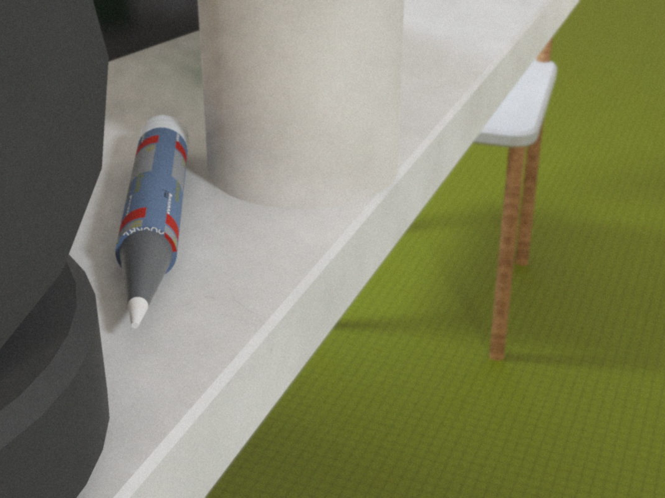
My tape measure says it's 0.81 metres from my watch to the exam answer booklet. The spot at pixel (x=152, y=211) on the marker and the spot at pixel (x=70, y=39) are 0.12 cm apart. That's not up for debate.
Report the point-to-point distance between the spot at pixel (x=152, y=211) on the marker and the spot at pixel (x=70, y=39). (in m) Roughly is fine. 0.12 cm can't be right. It looks like about 0.12 metres.
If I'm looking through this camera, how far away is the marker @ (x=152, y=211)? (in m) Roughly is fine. 0.3 metres
